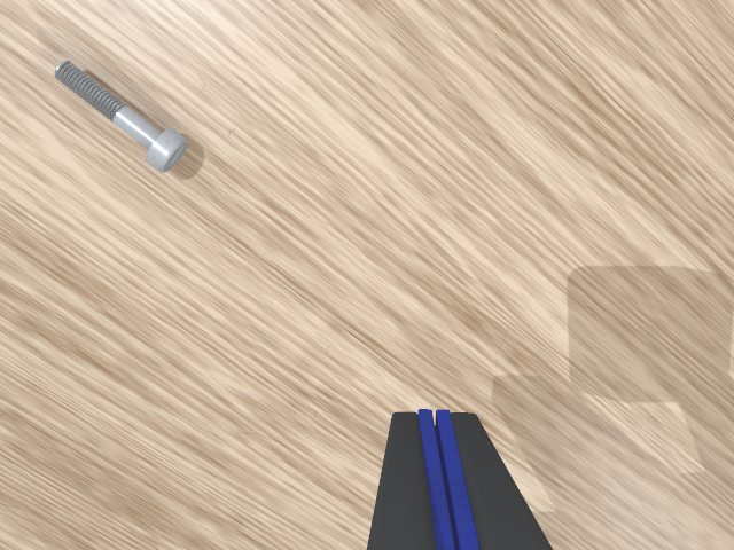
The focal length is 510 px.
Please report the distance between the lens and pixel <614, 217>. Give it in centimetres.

It's roughly 14.7 cm from the lens.

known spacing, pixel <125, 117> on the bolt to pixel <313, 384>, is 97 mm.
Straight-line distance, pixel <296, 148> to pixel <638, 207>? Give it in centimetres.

10.1 cm

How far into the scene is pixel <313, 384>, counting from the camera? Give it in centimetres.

16.9 cm from the camera.

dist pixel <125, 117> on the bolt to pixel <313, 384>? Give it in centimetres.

The answer is 9.7 cm.

